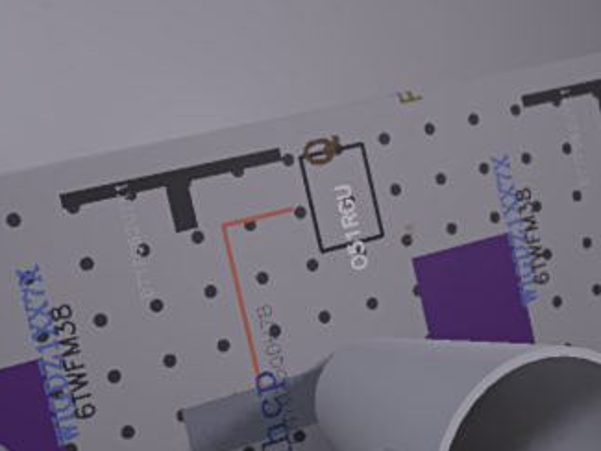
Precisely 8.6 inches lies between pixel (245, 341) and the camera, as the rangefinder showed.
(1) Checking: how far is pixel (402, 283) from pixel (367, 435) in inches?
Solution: 3.3 inches
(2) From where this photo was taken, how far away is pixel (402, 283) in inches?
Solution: 9.8 inches
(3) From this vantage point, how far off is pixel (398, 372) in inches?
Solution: 7.1 inches
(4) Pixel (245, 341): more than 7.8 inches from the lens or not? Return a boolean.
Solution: True
